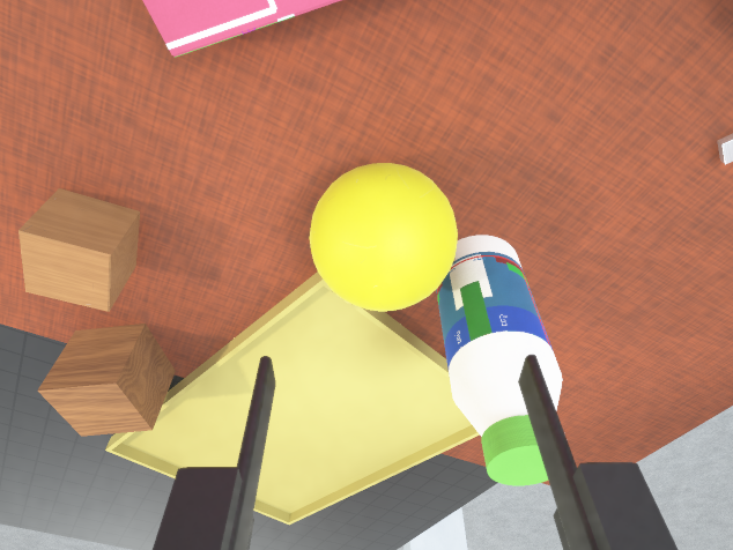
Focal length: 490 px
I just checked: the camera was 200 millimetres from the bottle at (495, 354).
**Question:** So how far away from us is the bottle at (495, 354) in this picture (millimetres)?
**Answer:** 200 millimetres

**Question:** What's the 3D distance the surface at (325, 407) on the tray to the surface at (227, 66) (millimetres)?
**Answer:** 239 millimetres

